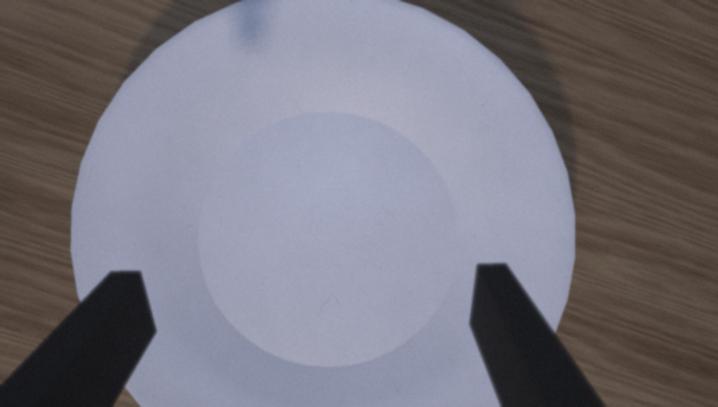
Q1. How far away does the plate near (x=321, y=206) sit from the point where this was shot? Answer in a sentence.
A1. It's roughly 181 millimetres from the lens.

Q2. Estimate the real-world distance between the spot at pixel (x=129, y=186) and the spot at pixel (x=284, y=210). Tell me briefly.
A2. 60 millimetres

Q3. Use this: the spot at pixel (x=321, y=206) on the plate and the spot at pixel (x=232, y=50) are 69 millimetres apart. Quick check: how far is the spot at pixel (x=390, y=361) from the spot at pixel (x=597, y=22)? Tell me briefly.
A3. Straight line: 168 millimetres.

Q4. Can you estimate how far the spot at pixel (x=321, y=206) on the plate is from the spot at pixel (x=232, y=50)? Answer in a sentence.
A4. It's 69 millimetres.

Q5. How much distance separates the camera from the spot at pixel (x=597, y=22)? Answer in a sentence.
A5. That's 178 millimetres.

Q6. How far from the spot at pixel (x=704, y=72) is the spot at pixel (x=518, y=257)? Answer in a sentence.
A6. It comes to 112 millimetres.

